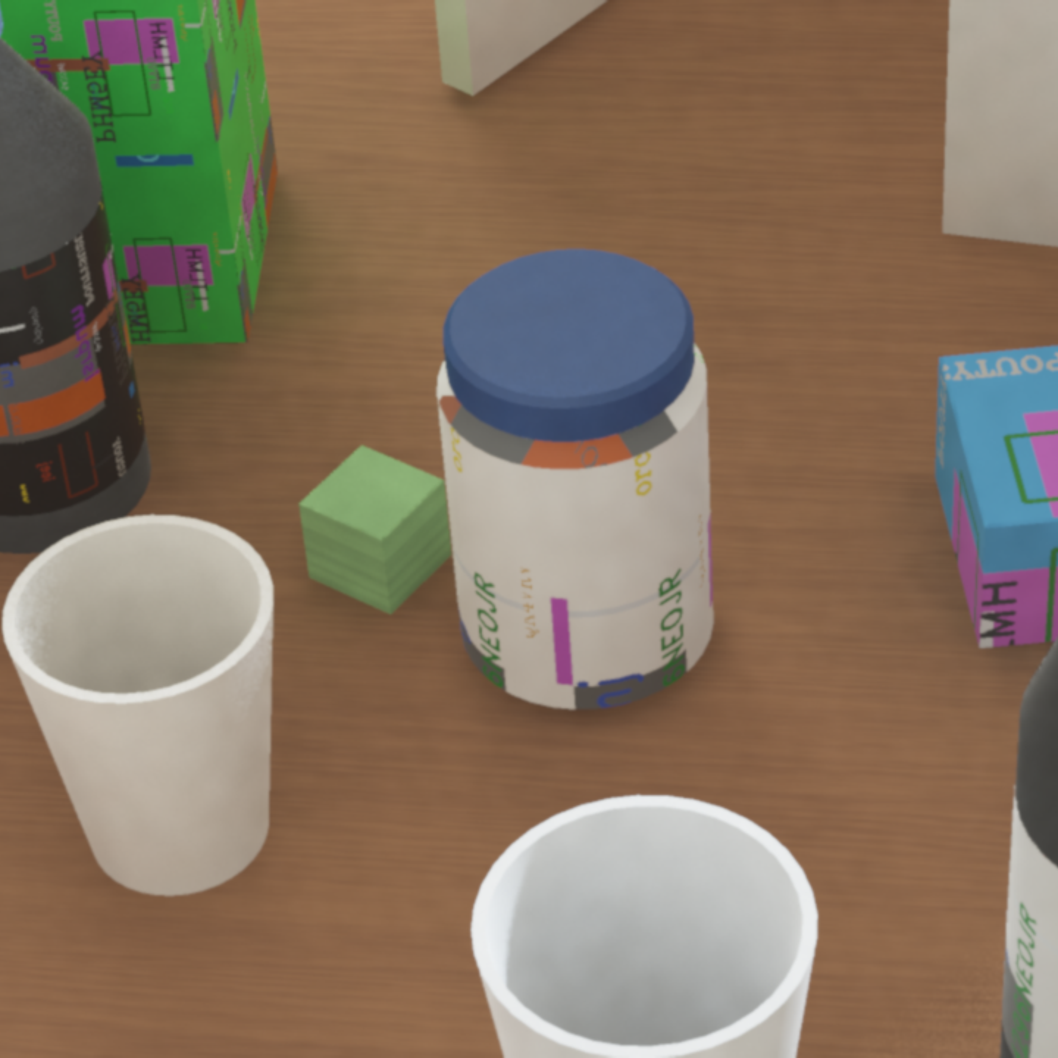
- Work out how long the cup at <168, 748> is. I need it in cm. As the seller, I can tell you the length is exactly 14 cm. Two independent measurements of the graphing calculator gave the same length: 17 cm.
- 14 cm
